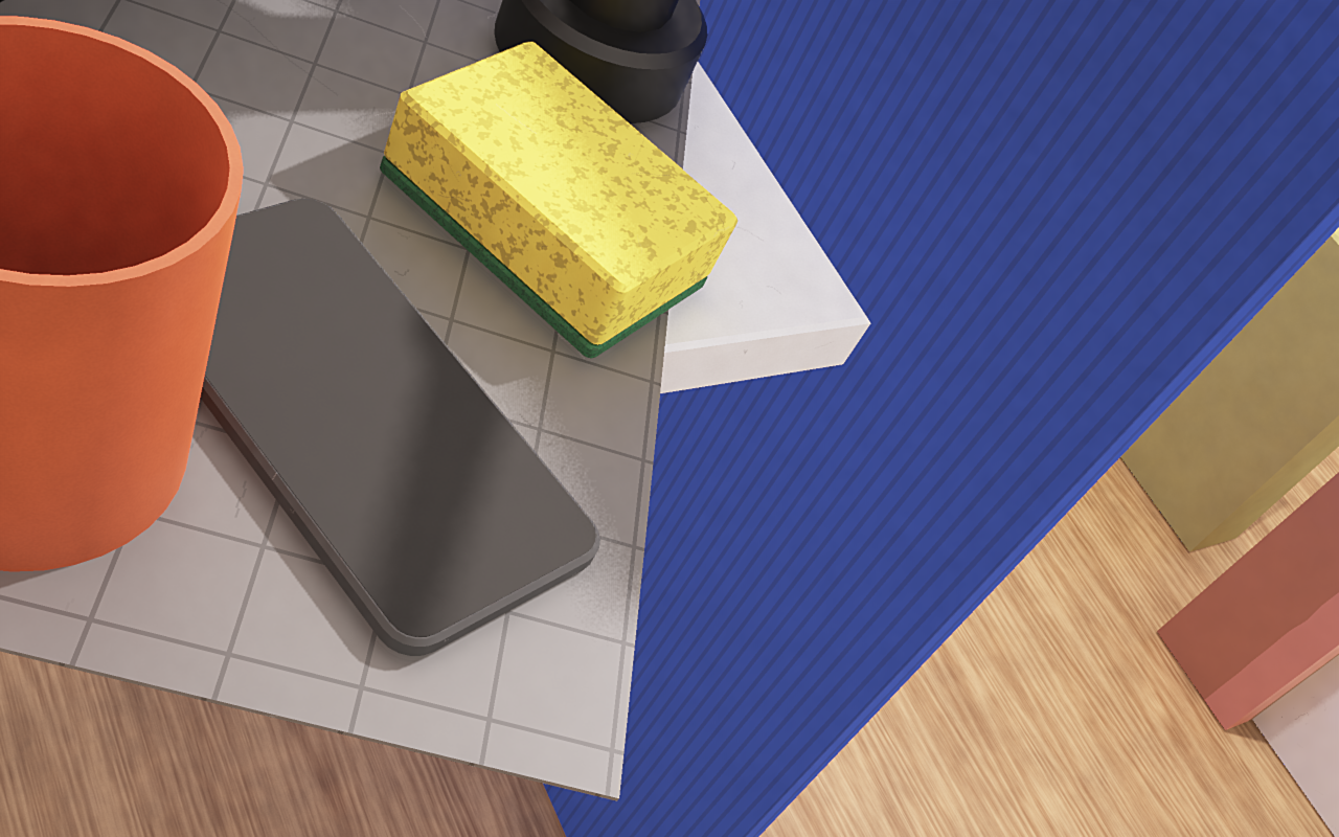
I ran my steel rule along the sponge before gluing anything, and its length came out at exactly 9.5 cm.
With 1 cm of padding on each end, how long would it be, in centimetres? That would be 11.5 cm.
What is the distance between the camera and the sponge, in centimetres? That's 41 cm.
